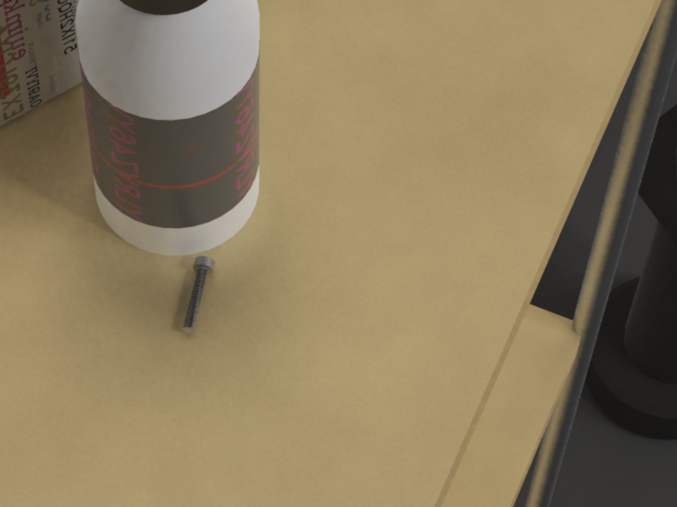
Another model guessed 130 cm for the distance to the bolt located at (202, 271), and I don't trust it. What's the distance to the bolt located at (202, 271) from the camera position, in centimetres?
62 cm
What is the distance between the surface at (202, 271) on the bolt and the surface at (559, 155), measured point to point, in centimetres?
11 cm
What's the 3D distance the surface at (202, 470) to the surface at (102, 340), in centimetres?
5 cm
